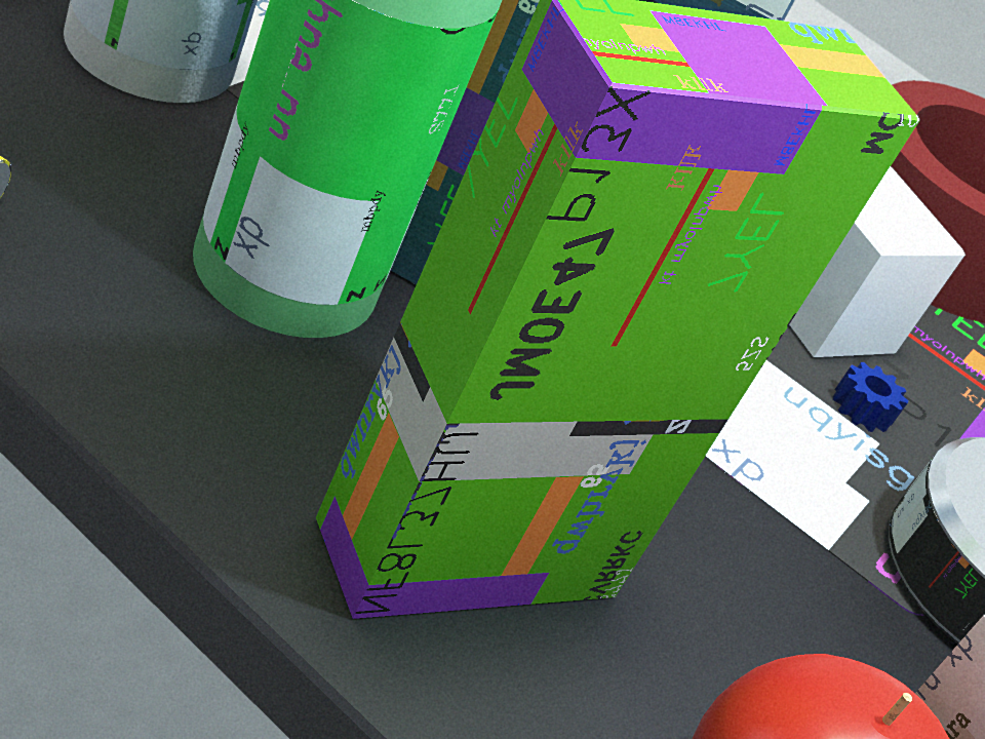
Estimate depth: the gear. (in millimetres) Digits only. 594
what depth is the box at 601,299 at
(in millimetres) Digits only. 382
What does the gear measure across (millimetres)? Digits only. 24
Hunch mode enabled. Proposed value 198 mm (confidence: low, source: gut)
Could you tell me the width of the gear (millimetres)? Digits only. 24
